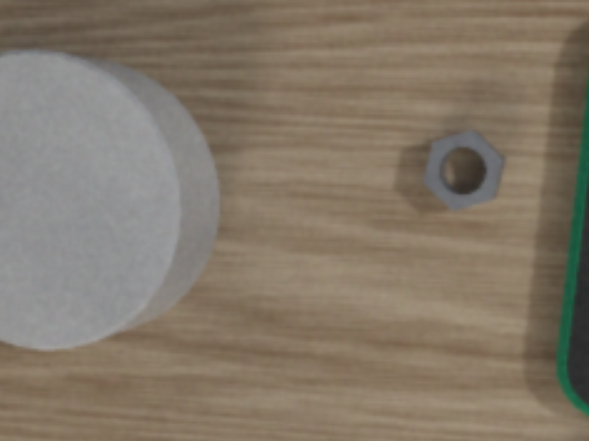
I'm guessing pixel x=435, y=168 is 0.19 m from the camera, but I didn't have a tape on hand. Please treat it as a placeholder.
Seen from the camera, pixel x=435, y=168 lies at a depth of 0.188 m.
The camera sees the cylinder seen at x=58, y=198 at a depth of 0.194 m.
